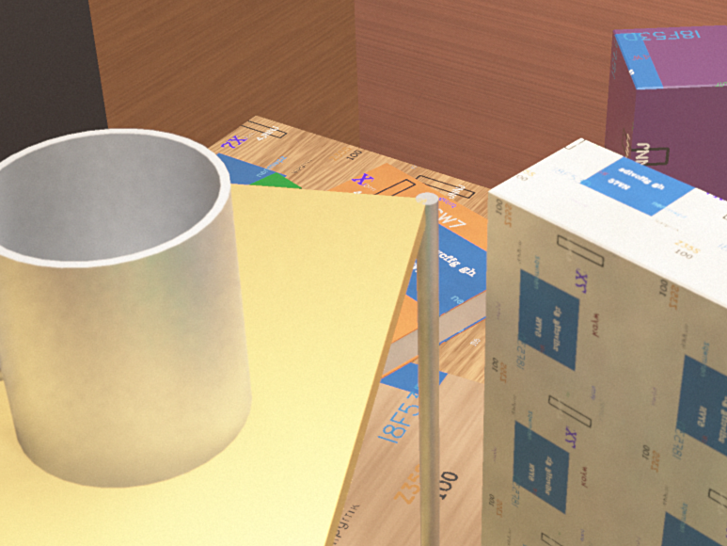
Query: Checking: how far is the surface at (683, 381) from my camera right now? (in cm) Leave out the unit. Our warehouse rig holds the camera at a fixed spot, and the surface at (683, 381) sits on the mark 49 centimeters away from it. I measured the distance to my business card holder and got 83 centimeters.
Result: 49
